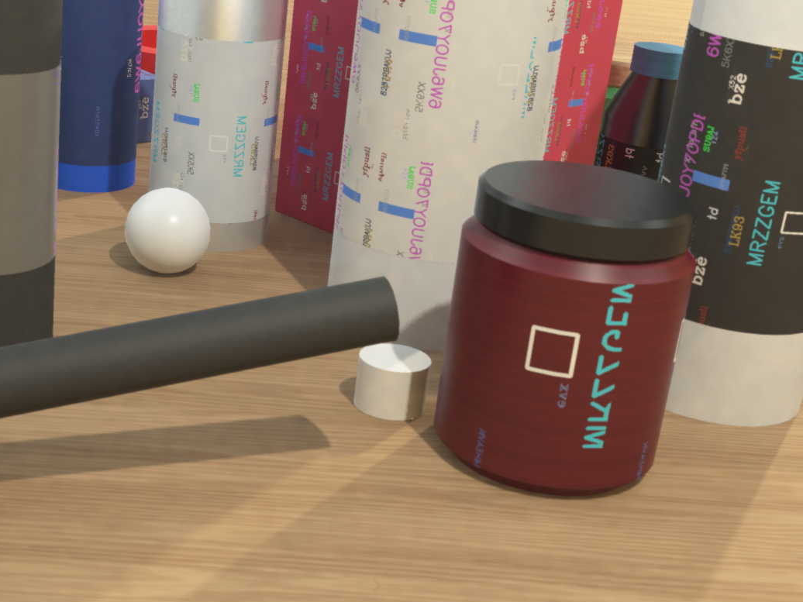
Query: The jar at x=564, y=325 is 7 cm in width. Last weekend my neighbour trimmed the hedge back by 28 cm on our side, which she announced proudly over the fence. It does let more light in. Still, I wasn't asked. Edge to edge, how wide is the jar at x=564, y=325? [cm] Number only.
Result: 7
